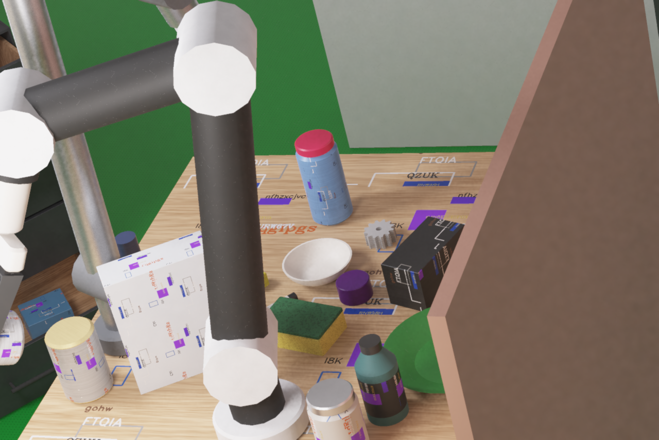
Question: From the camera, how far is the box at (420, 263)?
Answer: It's about 2.9 metres away.

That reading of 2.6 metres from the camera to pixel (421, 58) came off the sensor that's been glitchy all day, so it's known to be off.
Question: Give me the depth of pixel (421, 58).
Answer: It's about 4.7 metres away.

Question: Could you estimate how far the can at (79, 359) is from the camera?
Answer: About 2.8 metres from the camera.

